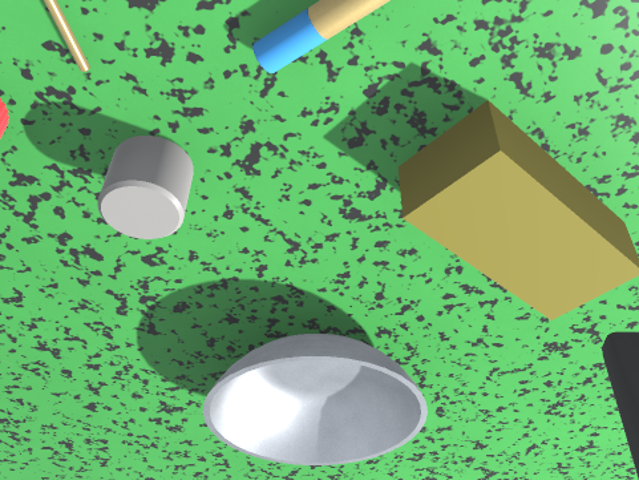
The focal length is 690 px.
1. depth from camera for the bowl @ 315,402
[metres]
0.365 m
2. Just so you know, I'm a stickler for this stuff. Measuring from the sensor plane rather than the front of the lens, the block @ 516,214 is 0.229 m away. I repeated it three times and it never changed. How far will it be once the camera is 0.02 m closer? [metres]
0.209 m
